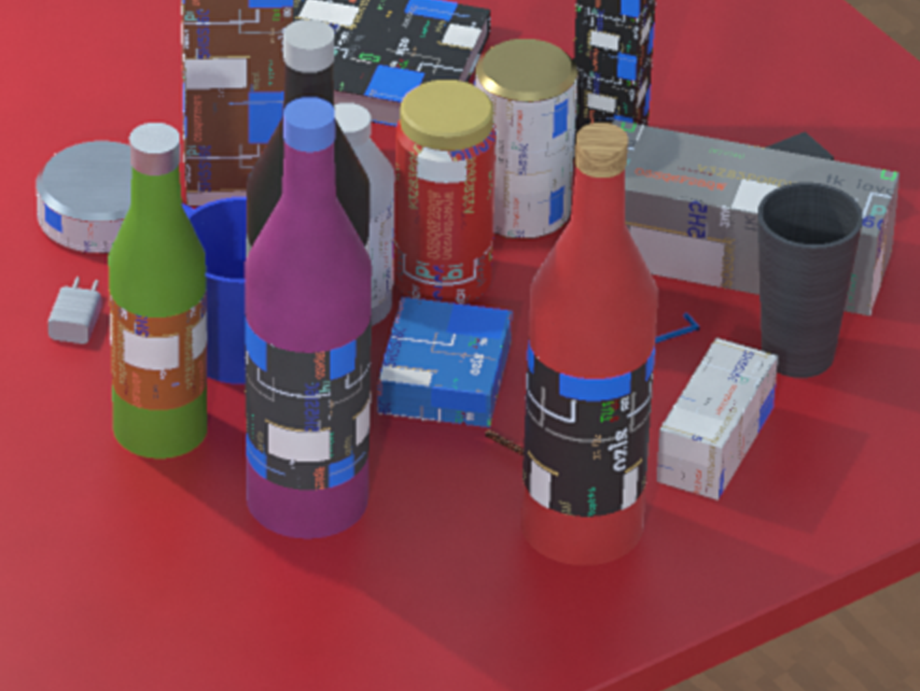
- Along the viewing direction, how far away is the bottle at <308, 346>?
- 301 cm.
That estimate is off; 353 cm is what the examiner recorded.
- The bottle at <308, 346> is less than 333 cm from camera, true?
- Nope.
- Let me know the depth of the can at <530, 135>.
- 384 cm.
